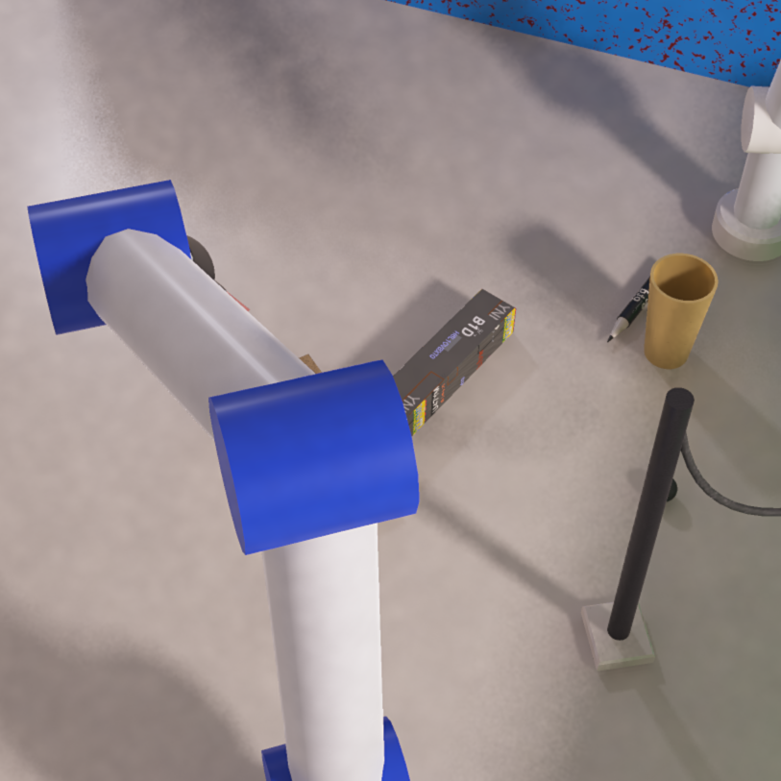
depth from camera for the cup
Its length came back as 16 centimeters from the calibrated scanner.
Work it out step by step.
Actual span = 16.0 cm, as given
Endpoints: (676, 368), (686, 253)
Apparent span = √((686 - 676)² + (368 - 253)²) = 115 px
Focal length ≈ 1470 px
Distance = focal length × actual span / apparent span = 1470 × 16.0 / 115 = 204.5 cm
